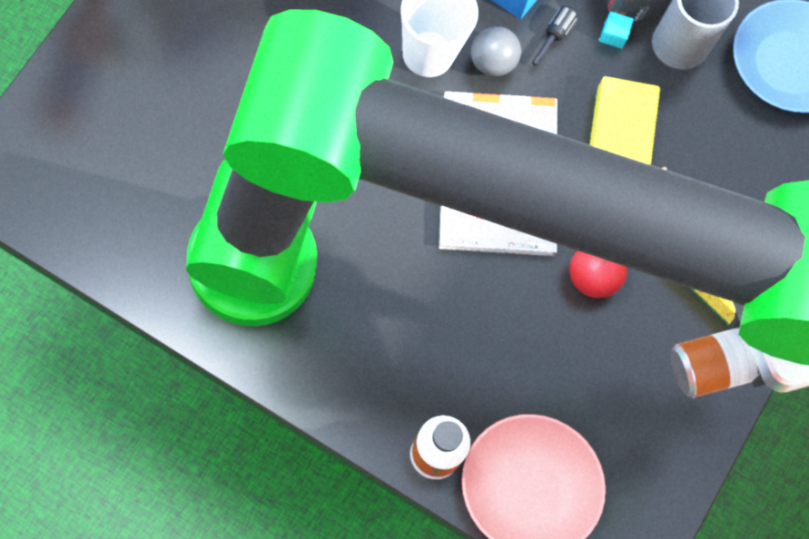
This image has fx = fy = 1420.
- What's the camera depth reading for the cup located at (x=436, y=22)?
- 1.65 meters
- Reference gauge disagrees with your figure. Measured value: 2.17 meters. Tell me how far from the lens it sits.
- 2.17 meters
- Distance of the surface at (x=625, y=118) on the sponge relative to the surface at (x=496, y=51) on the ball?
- 0.21 meters
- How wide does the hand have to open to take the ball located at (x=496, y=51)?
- 0.07 meters
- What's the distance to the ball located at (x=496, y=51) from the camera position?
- 2.11 meters
